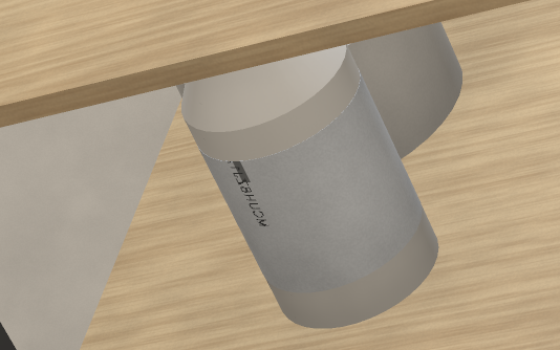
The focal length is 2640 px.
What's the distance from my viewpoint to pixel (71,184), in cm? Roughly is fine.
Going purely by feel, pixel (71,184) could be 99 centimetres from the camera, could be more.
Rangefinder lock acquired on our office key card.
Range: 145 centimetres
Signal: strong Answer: 130 centimetres
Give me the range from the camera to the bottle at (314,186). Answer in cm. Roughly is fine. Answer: 80 centimetres
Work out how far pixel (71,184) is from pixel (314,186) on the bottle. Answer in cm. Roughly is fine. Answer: 52 centimetres
